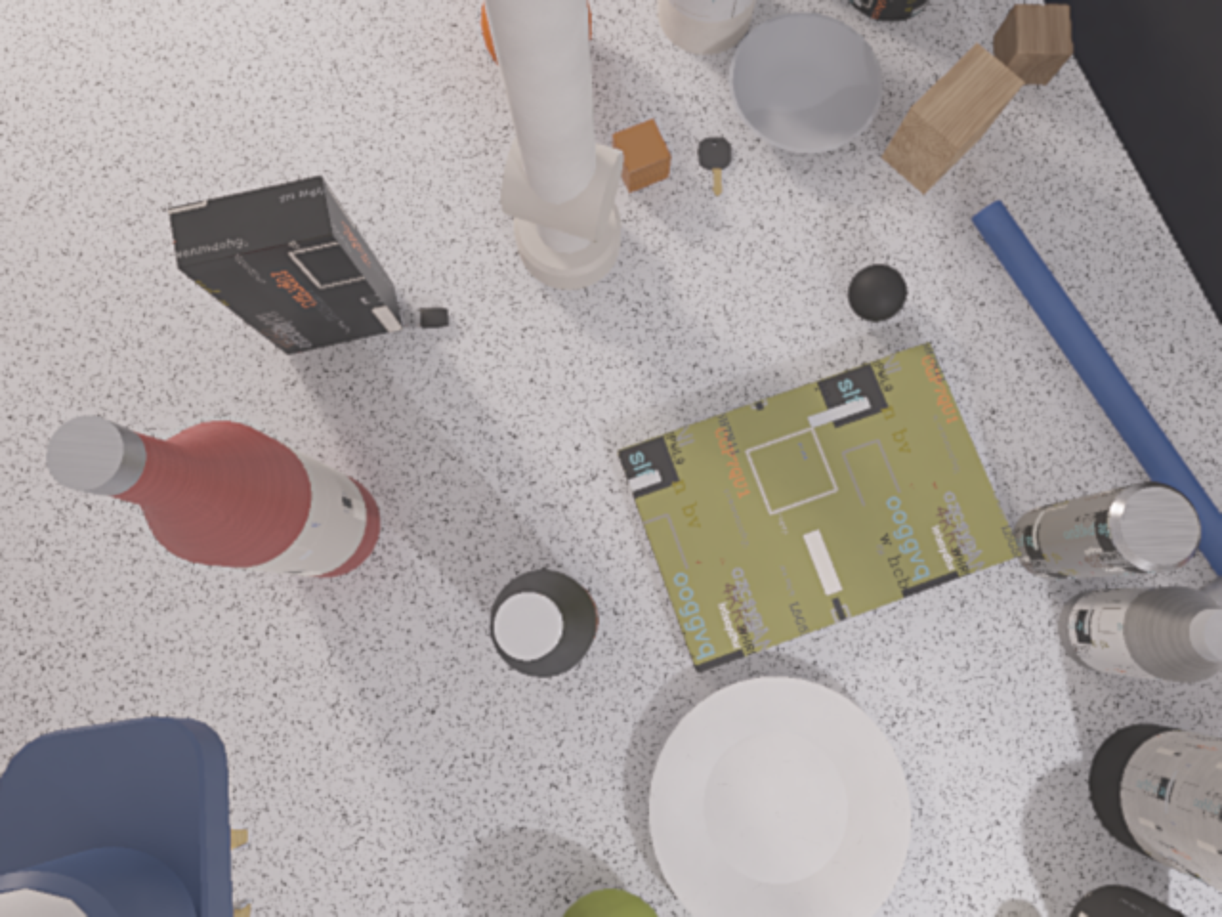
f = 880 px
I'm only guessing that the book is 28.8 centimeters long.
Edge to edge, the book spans 16.5 centimeters.
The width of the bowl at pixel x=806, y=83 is 11.7 centimeters.
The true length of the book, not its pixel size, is 24.4 centimeters.
